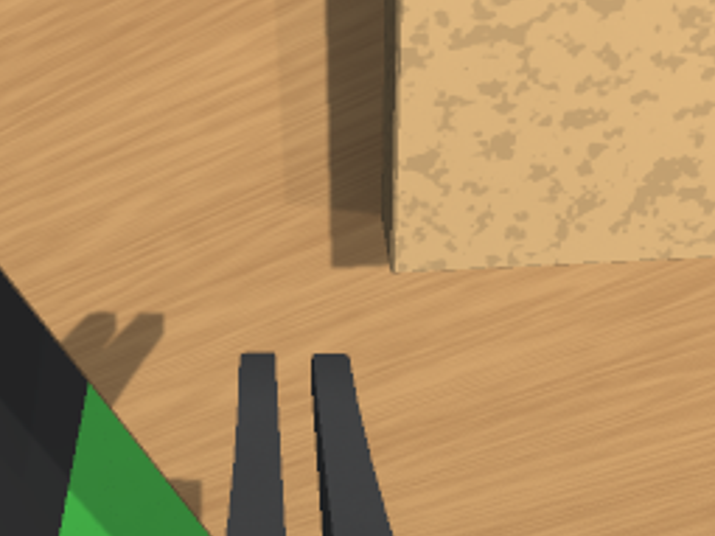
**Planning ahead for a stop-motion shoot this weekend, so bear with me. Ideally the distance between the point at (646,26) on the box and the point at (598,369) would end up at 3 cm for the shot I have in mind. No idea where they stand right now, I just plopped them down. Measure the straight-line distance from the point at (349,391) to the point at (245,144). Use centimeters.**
They're about 9 cm apart.

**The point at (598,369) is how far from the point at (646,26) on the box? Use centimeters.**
It comes to 11 cm.

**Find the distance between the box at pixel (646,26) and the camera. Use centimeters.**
That's 20 cm.

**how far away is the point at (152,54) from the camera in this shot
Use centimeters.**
That's 22 cm.

